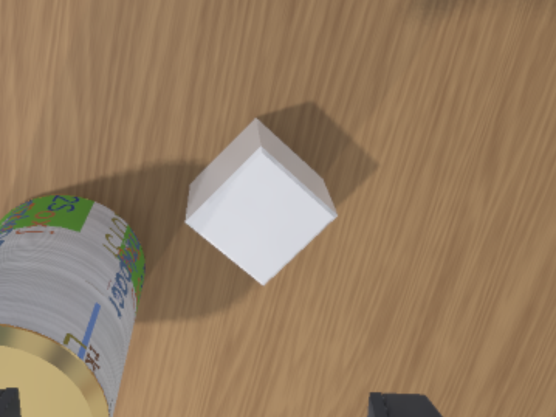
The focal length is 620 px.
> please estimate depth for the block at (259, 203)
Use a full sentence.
The block at (259, 203) has a depth from the camera of 254 mm.
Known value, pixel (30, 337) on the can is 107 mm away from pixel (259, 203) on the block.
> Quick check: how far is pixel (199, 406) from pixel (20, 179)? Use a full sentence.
Measured in 3D, the distance from pixel (199, 406) to pixel (20, 179) is 169 mm.
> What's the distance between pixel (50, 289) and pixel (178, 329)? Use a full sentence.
As the crow flies, pixel (50, 289) to pixel (178, 329) is 127 mm.
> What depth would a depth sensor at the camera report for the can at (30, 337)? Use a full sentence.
The distance between the lens and the can at (30, 337) is 215 mm.
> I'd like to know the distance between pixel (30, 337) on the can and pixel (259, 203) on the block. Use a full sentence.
Pixel (30, 337) on the can and pixel (259, 203) on the block are 107 mm apart.
